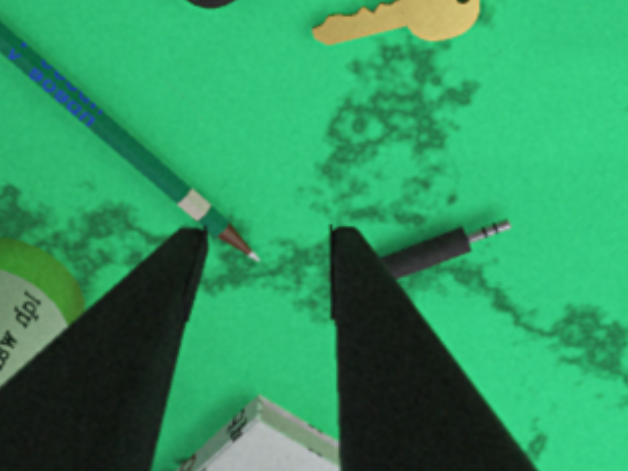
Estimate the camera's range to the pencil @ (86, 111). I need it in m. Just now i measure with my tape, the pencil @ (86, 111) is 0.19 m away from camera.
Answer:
0.19
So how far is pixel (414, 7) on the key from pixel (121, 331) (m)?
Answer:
0.122
